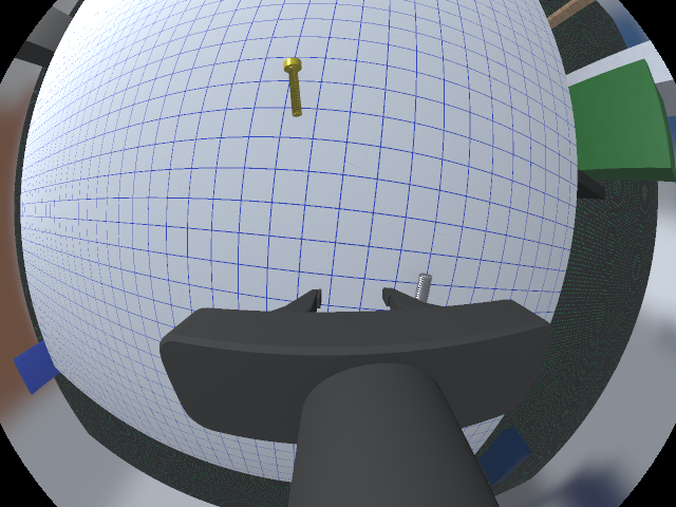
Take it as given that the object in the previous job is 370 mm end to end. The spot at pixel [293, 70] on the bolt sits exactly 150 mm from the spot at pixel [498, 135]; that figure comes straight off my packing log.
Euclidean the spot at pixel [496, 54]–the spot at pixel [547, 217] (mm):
147
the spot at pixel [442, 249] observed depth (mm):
147
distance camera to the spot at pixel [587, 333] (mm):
900
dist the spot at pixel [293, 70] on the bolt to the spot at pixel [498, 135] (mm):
150
